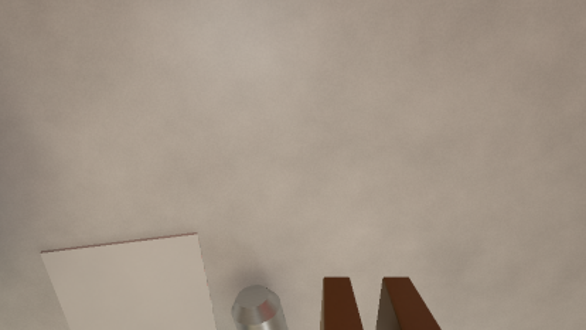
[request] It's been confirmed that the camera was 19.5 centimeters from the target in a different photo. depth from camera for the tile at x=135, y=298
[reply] Approximately 24.3 centimeters
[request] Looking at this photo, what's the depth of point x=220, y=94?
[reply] Approximately 20.6 centimeters
